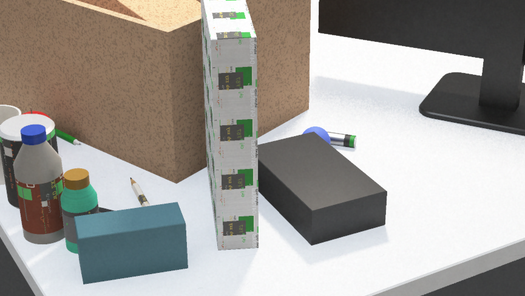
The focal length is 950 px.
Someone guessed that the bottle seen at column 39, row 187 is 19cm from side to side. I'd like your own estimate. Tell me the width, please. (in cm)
5.7cm
